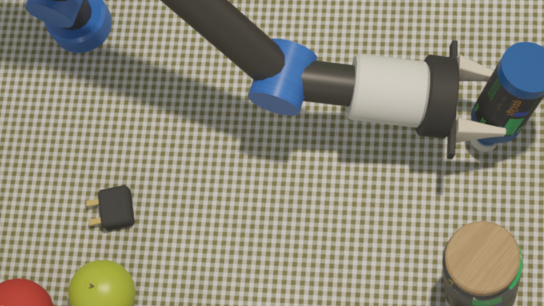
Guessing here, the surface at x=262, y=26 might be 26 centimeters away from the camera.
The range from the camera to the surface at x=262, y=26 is 139 centimeters.
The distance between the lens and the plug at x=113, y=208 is 132 centimeters.
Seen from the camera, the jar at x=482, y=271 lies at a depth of 112 centimeters.
